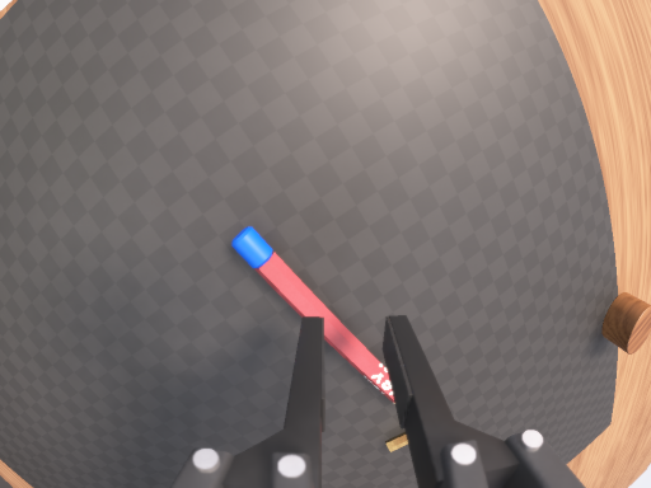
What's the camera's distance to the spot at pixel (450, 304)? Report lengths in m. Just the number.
0.137

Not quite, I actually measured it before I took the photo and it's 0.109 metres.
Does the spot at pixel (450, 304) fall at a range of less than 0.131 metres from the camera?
yep

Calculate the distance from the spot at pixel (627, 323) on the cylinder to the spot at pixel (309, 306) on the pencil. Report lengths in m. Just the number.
0.156

